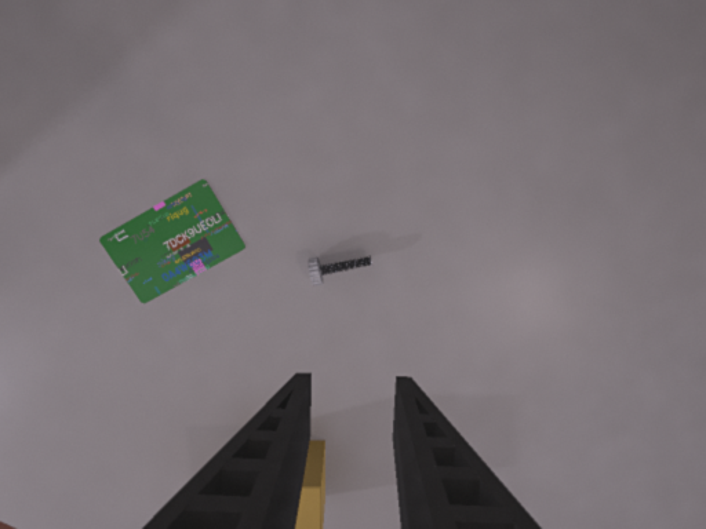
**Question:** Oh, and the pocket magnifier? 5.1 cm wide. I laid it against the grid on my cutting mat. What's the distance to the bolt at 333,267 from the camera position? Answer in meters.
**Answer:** 0.291

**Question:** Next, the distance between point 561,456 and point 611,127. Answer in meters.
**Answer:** 0.244

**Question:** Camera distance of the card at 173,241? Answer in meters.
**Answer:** 0.299

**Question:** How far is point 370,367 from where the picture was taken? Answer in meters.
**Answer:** 0.321

